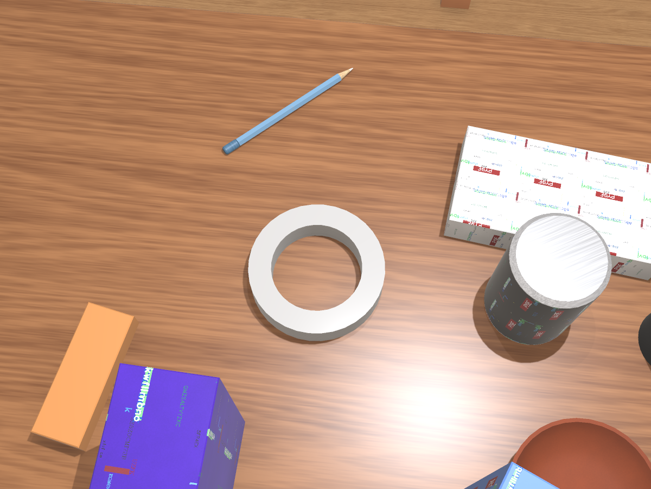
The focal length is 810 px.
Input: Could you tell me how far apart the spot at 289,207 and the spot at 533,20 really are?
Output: 139.1 cm.
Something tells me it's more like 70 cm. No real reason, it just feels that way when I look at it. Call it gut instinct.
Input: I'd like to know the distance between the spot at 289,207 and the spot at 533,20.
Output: 139.1 cm.
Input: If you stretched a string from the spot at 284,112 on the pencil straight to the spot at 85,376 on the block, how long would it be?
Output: 29.2 cm.
